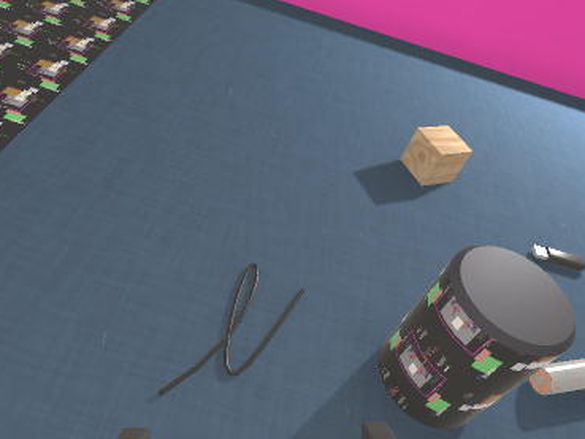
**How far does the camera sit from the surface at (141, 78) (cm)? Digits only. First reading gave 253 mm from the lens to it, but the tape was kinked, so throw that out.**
50.9

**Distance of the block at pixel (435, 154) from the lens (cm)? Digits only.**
48.6

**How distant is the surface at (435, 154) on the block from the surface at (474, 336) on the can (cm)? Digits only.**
26.9

